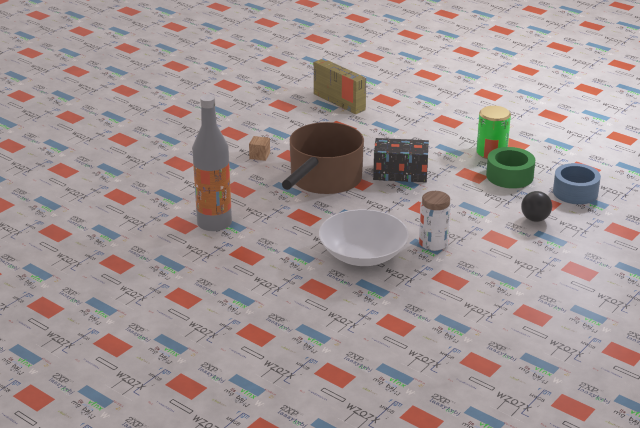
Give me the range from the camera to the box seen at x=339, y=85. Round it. 3.1 meters.
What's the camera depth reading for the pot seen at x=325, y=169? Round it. 2.7 meters.
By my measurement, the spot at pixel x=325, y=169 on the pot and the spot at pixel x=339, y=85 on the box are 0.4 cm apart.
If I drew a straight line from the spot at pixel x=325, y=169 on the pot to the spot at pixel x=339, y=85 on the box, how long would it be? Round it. I think there's been a mix-up: it looks like 0.4 meters, not 0.4 cm.
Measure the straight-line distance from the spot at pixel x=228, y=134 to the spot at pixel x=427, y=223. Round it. 0.7 meters.
